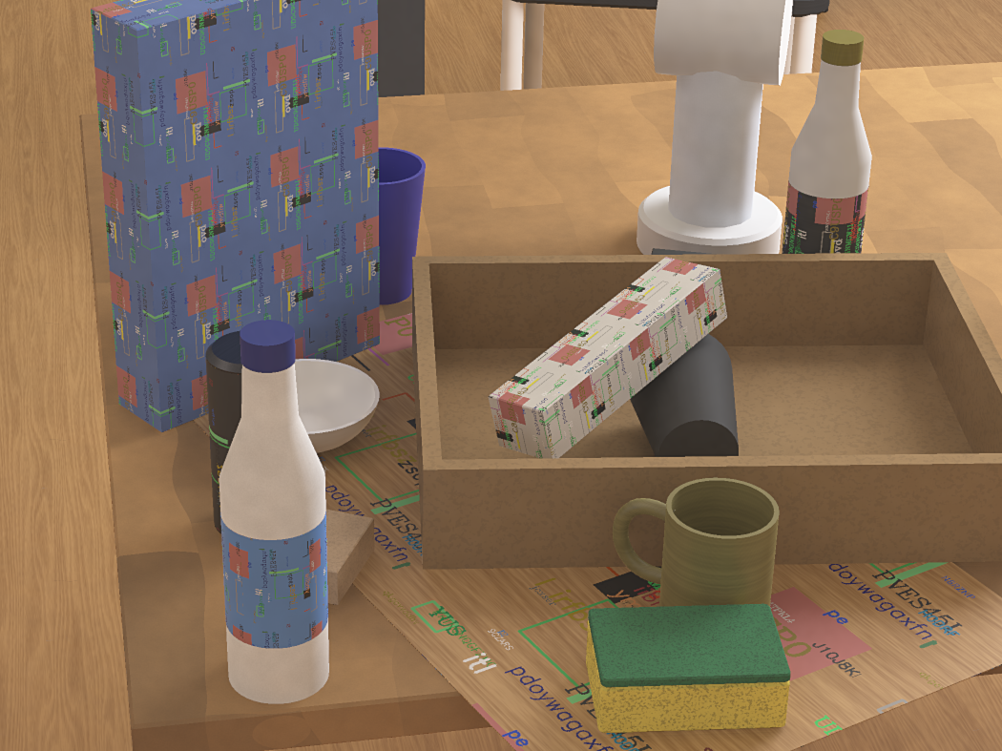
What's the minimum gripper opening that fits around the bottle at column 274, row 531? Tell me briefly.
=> The span of the bottle at column 274, row 531 from edge to edge is 0.06 m.
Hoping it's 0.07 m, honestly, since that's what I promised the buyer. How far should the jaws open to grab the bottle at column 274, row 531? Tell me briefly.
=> The true width of the bottle at column 274, row 531 is 0.06 m.
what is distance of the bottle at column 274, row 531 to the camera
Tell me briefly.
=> The distance from the camera to the bottle at column 274, row 531 is 1.25 m.
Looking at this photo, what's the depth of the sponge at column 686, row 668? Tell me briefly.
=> The sponge at column 686, row 668 has a depth from the camera of 1.28 m.
